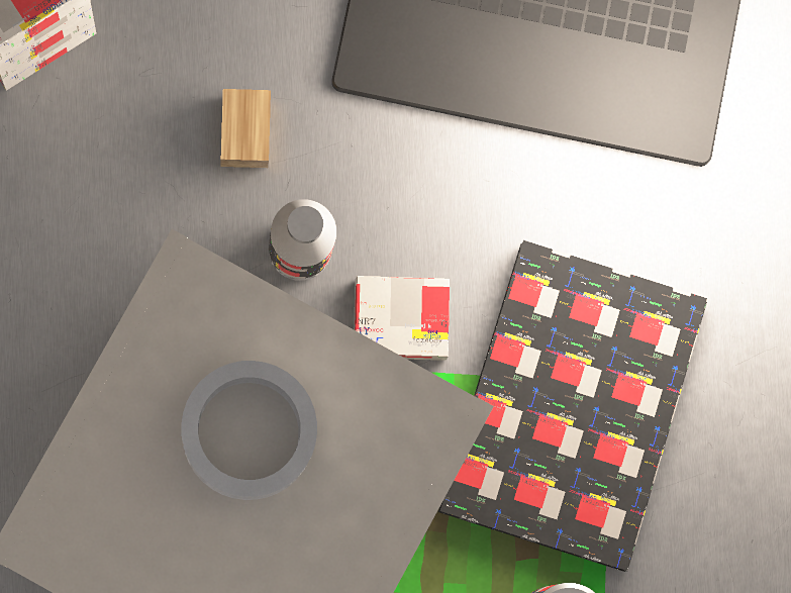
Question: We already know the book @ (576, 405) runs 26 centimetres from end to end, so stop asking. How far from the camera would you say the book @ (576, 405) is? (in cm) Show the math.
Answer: Actual size ≈ 26.0 cm (your figure)
Endpoints: (532, 542), (616, 270)
Size in the image = √((616 − 532)² + (542 − 270)²) = 285 px
Focal length ≈ 2920 px
Distance from the camera = focal length × actual size ÷ size in the image = 2920 × 26.0 ÷ 285 = 266.4 cm
